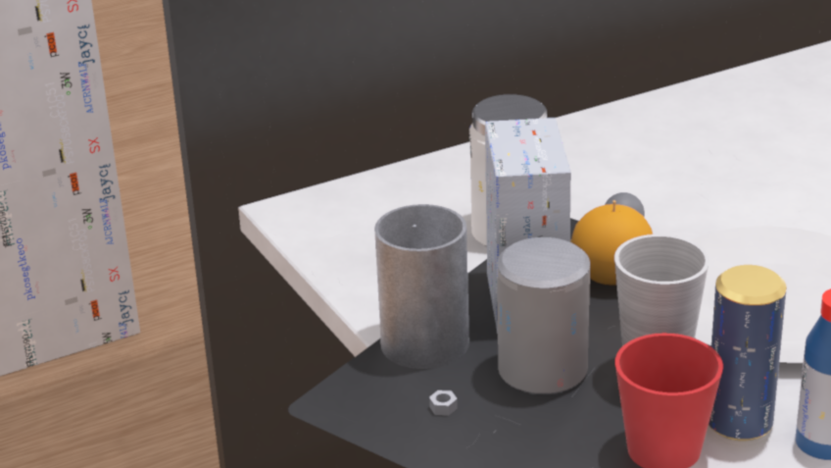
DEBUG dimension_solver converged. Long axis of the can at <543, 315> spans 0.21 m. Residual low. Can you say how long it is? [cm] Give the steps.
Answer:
Actual span ≈ 21.0 cm, as given
There's nothing to calculate: the length is 21.0 cm.
